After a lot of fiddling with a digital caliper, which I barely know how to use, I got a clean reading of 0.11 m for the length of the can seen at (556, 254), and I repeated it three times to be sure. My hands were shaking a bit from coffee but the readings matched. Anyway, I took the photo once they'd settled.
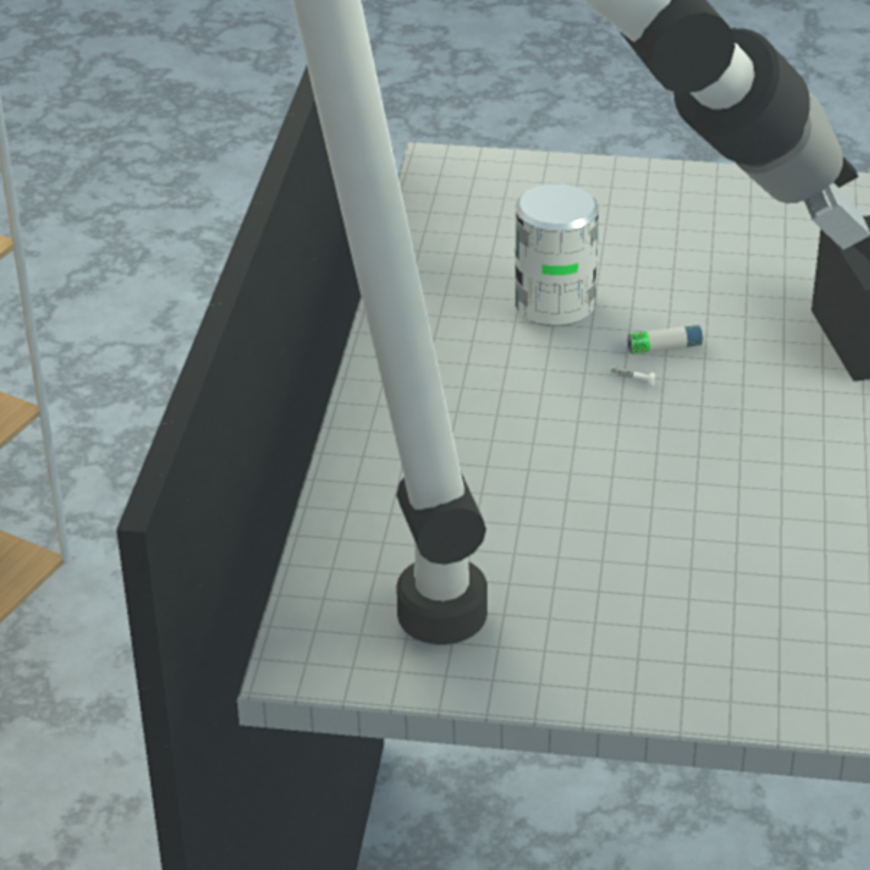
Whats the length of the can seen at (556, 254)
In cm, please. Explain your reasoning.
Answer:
Real span ≈ 11.0 cm (your figure)
No estimate is needed, so the answer is 11.0 cm.
